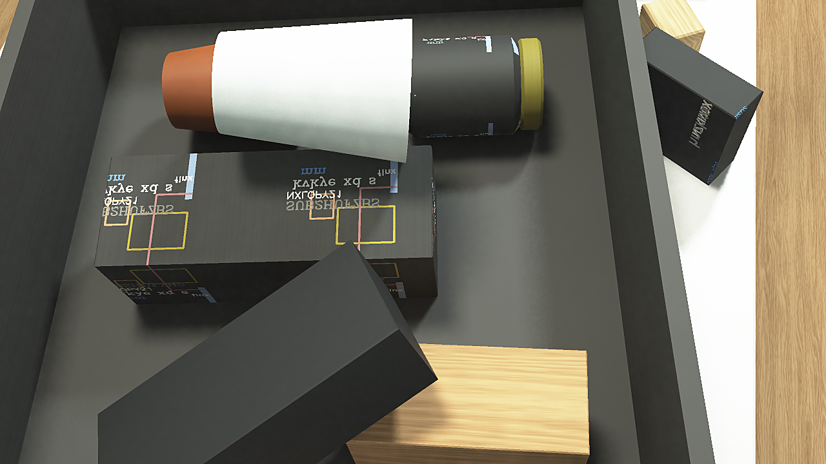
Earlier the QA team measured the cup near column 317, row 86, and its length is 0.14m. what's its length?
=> It's 0.14m long.
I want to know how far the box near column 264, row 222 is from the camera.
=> The camera is 0.661m from the box near column 264, row 222.
